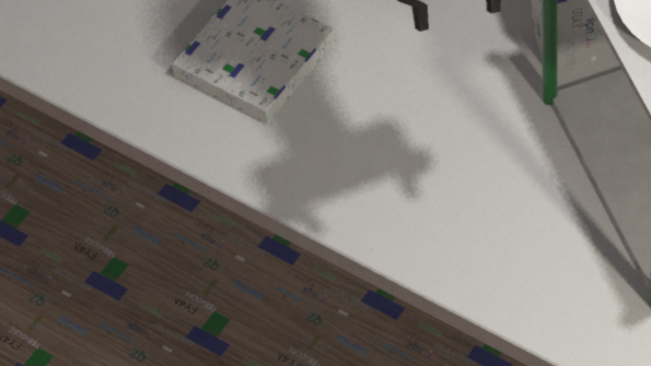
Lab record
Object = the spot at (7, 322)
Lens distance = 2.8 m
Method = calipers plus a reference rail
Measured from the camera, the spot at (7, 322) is 2.8 m away.
